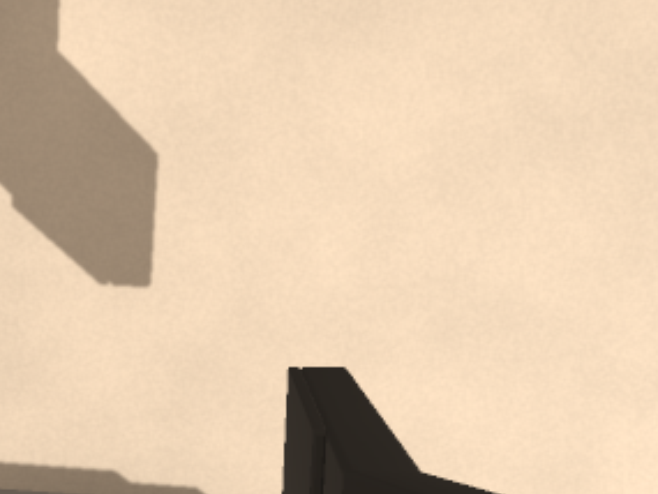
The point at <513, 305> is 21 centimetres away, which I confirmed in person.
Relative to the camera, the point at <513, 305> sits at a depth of 21 centimetres.
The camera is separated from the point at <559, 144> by 20.2 centimetres.
